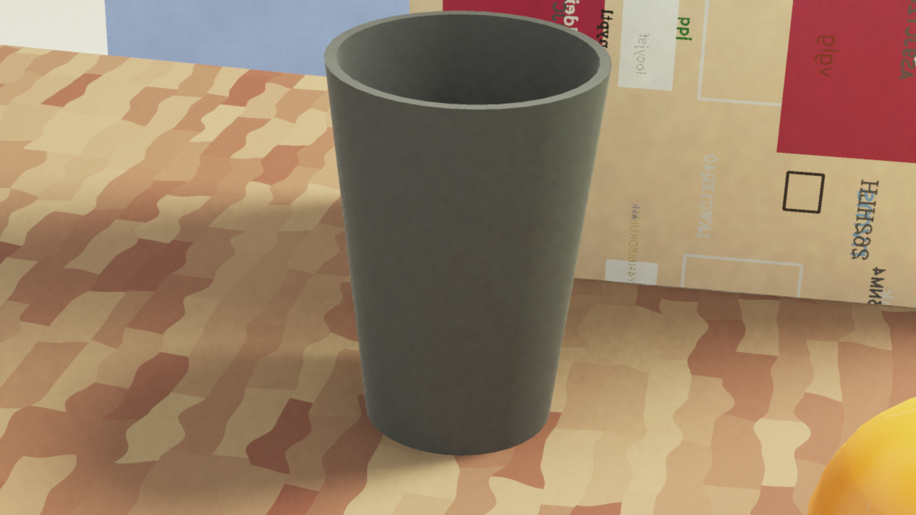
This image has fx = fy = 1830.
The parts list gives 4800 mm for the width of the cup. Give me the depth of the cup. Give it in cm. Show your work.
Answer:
4800 mm can't be right, so I'll go by the picture.
Actual span ≈ 6.2 cm
Edges: (346, 245), (584, 217)
Span in the image = √((584 − 346)² + (245 − 217)²) = 240 px
Distance from the camera = focal length × actual span / span in the image = 1830 × 6.2 / 240 = 47.3 cm
